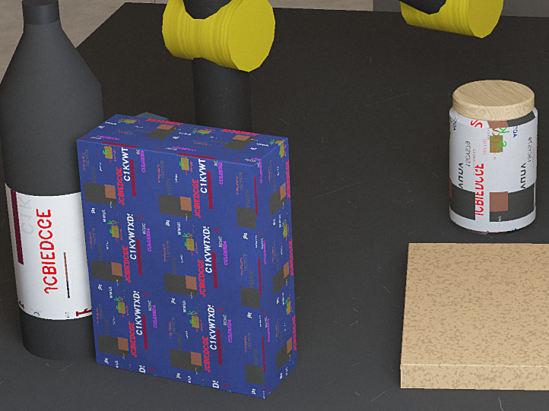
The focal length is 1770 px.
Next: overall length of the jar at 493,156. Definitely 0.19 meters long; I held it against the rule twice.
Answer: 0.19 meters
